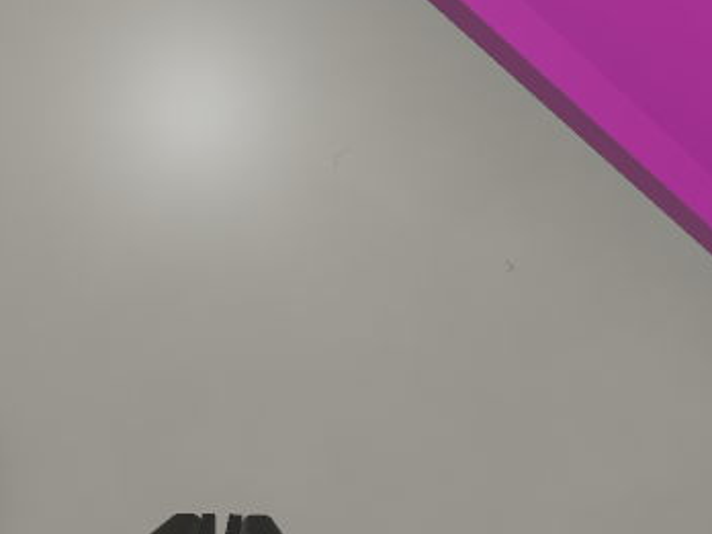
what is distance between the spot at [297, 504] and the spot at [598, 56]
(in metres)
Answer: around 0.14 metres
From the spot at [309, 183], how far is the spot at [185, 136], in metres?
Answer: around 0.03 metres
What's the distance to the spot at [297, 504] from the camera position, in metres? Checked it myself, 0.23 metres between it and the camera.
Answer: 0.23 metres
